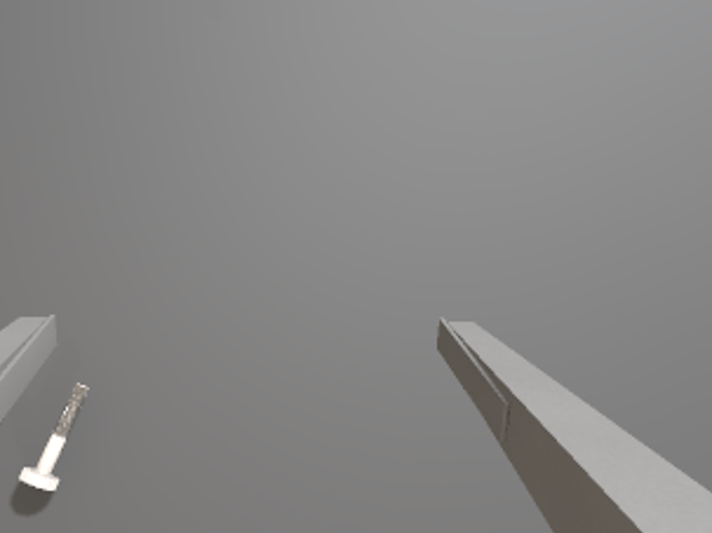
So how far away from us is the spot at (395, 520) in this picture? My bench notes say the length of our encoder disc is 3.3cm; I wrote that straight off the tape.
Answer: 20.5cm
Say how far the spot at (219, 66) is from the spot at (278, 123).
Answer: 3.9cm
